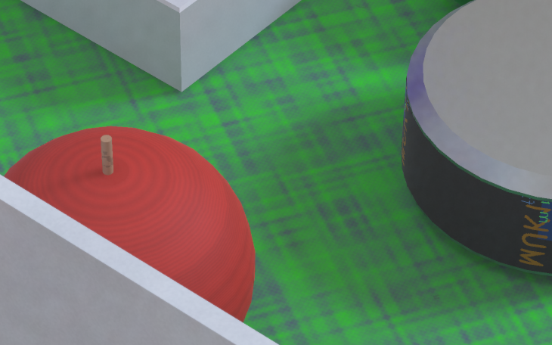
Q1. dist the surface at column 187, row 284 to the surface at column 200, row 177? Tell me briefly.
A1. Close to 2.8cm.

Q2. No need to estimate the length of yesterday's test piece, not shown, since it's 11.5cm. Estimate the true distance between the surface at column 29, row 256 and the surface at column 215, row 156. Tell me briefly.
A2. Around 18.3cm, point to point.

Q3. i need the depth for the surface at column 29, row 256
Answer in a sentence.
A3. It's about 42.4cm away.

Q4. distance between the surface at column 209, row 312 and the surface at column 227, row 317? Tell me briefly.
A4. approx 0.3cm

